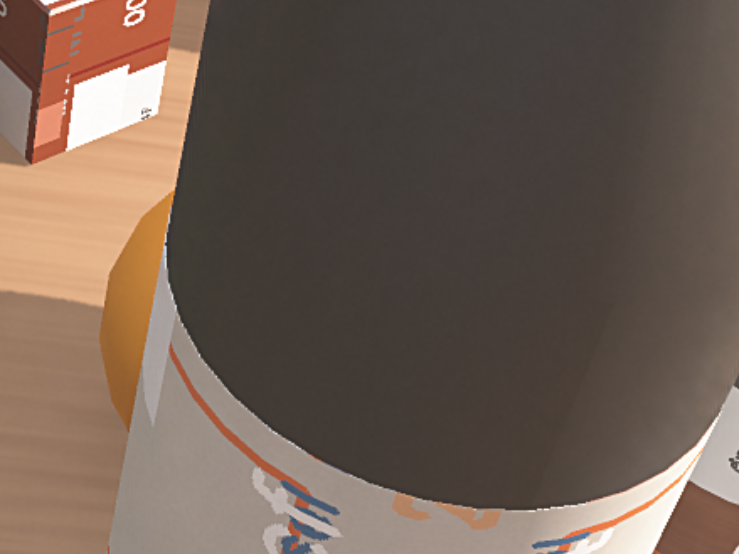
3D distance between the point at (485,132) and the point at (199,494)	0.074 m
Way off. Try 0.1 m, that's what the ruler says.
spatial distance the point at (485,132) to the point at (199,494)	0.1 m
